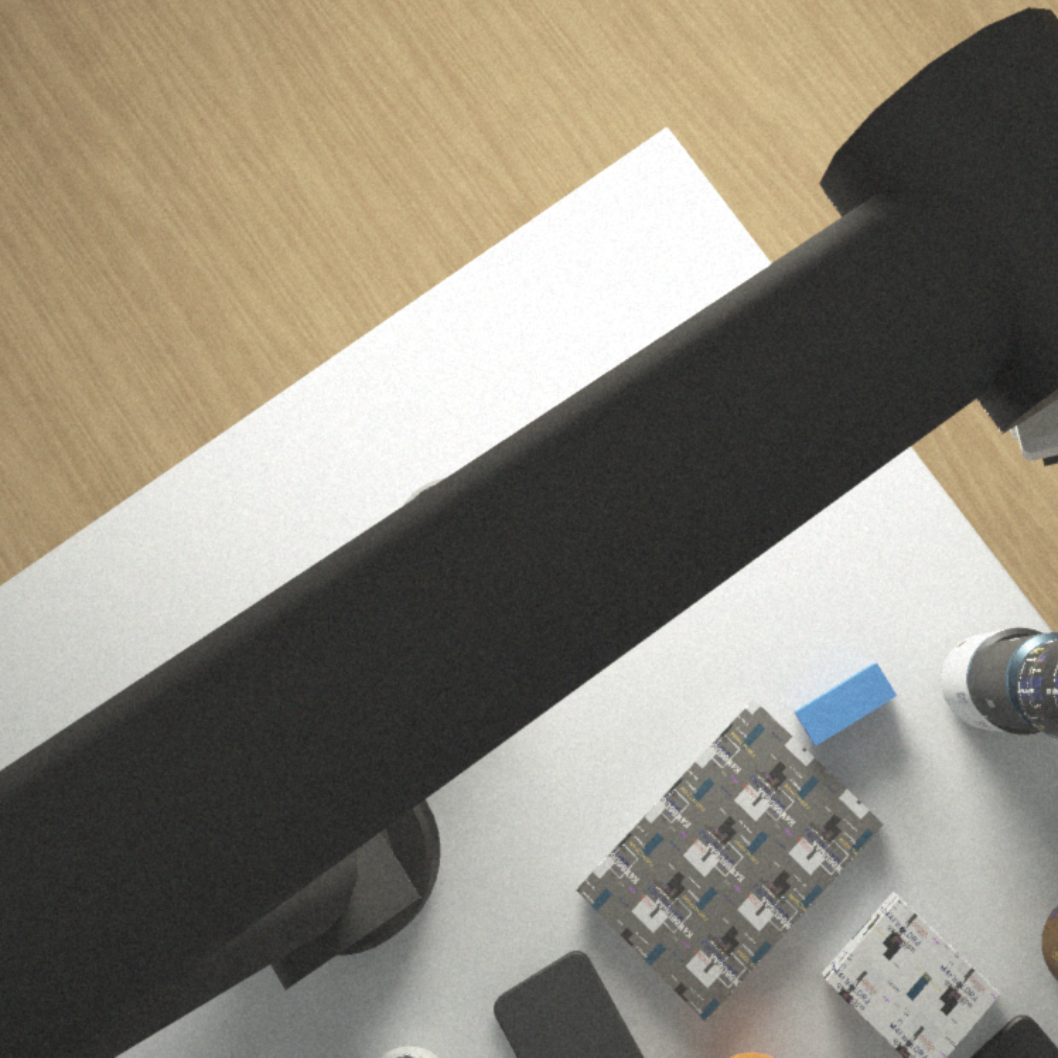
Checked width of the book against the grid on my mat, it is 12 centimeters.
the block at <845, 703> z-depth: 95 centimeters
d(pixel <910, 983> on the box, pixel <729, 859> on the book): 14 centimeters
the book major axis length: 18 centimeters
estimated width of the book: 12 centimeters
